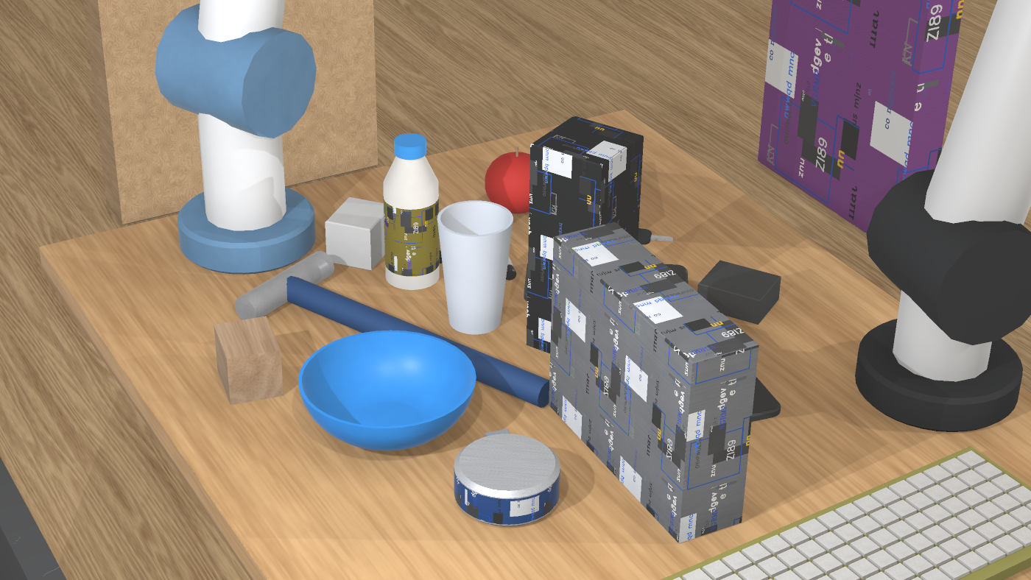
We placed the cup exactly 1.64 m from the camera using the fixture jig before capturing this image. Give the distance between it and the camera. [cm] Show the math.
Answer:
Distance ~ 164.0 cm (from the question)
No estimate is needed, so the answer is 164.0 cm.
